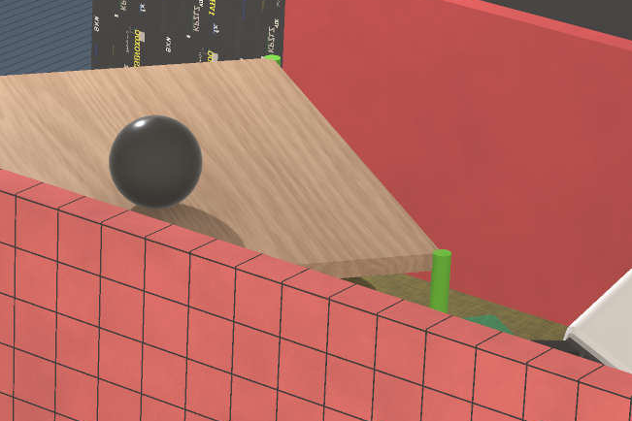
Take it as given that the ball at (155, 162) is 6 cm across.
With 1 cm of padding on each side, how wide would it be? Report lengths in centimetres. 8
